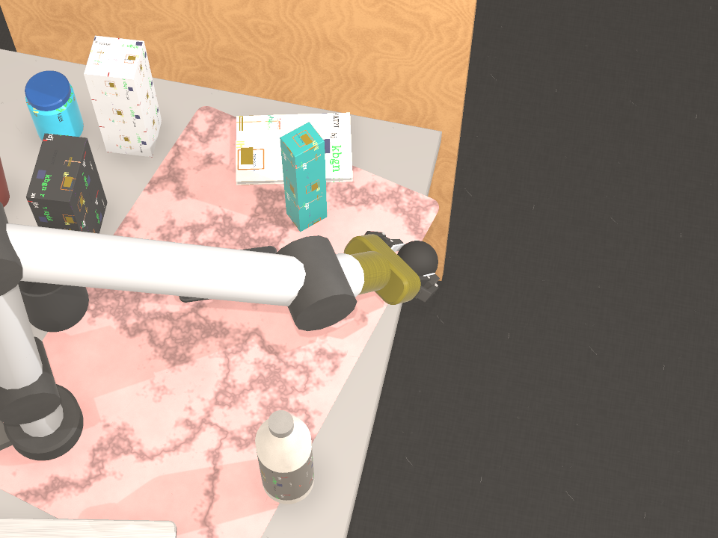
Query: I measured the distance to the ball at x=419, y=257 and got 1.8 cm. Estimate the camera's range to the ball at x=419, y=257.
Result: That 1.8 cm doesn't fit this picture. I'd estimate 1.75 meters.
